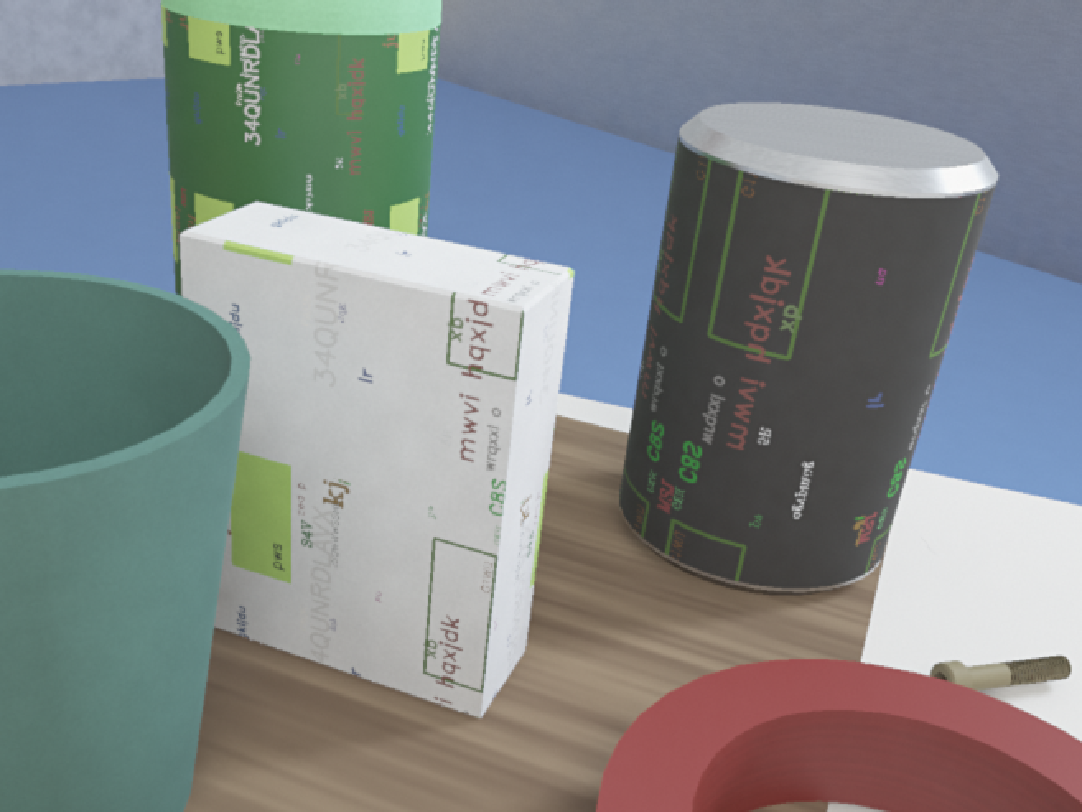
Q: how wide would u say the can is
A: About 0.07 meters.
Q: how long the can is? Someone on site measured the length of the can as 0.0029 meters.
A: That 0.0029 meters doesn't fit this picture. I'd estimate 0.122 meters.
